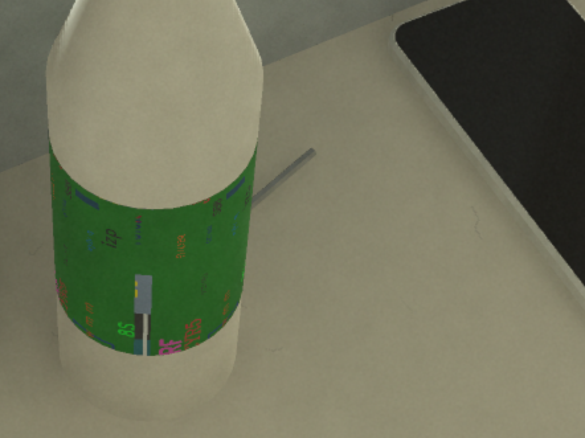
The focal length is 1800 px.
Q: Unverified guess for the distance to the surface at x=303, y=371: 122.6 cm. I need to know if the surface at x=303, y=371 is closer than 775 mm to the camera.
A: yes
